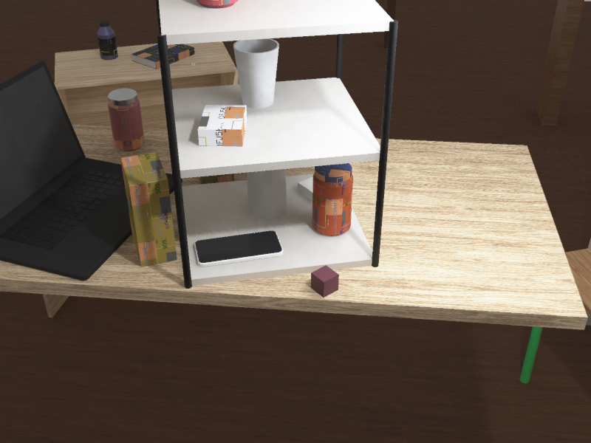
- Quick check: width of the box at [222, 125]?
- About 0.073 m.
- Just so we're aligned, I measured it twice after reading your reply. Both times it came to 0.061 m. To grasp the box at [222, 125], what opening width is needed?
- 0.061 m.
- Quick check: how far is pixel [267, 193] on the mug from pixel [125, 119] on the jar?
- About 0.353 m.
